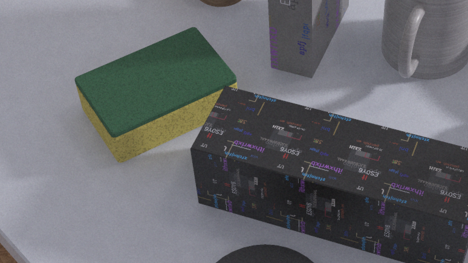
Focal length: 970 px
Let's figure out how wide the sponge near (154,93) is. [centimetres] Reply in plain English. The sponge near (154,93) measures 8 centimetres across.
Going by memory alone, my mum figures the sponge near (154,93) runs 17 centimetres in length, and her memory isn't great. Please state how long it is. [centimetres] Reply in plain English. The longest visible dimension of the sponge near (154,93) is 11.7 centimetres.
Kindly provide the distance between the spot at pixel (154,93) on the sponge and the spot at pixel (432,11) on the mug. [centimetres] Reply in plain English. Measured point to point, the spot at pixel (154,93) on the sponge and the spot at pixel (432,11) on the mug are 22.9 centimetres apart.
